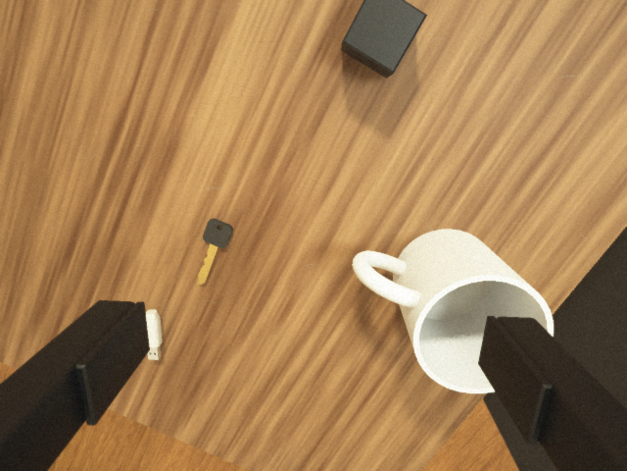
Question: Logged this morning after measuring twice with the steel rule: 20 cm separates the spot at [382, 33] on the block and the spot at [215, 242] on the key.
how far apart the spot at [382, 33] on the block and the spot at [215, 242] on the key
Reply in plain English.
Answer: The 3D distance between the spot at [382, 33] on the block and the spot at [215, 242] on the key comes to 20 cm.

